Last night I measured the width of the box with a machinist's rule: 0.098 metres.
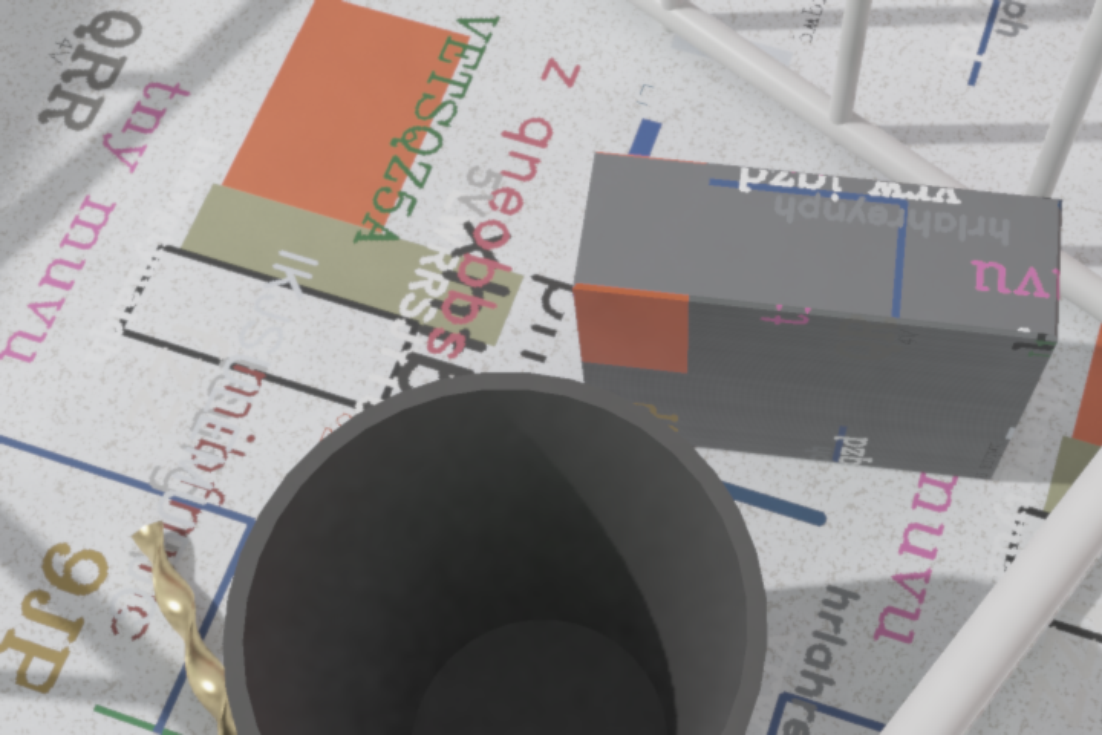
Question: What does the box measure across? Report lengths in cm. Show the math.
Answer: Actual span ~ 9.8 cm (as stated)
No estimate is needed, so the answer is 9.8 cm.
